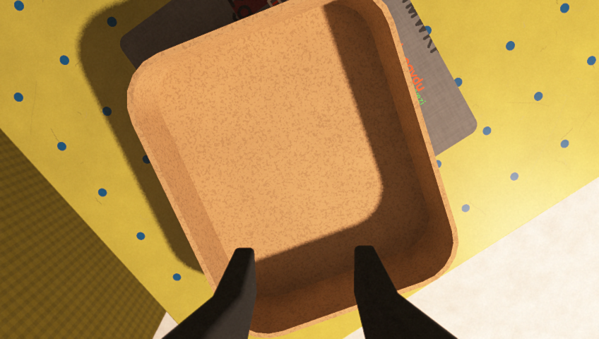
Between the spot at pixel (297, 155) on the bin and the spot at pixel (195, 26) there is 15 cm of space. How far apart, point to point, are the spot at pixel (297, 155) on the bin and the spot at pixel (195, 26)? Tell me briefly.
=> 15 cm
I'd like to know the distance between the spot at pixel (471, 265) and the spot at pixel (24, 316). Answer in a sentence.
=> I get 120.5 cm.
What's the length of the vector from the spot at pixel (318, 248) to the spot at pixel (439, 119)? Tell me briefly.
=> 17.6 cm
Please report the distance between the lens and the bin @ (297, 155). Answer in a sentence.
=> The depth is 38.4 cm.
